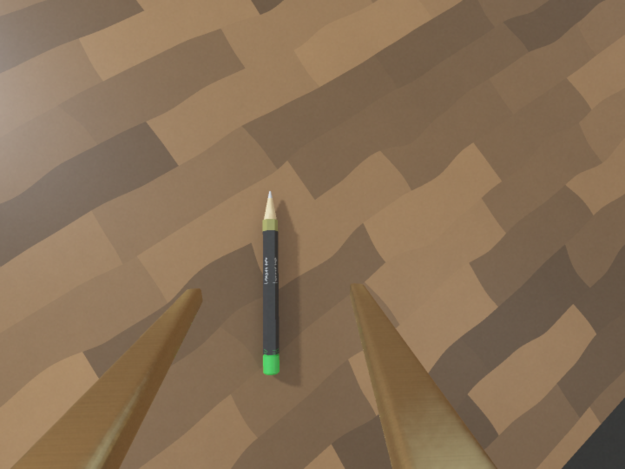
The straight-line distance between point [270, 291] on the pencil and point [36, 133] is 18.5 cm.
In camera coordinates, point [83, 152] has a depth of 22.4 cm.
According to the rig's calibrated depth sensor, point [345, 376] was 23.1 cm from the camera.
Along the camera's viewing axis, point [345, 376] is 23.1 cm out.
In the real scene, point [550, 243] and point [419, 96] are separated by 16.1 cm, point to point.
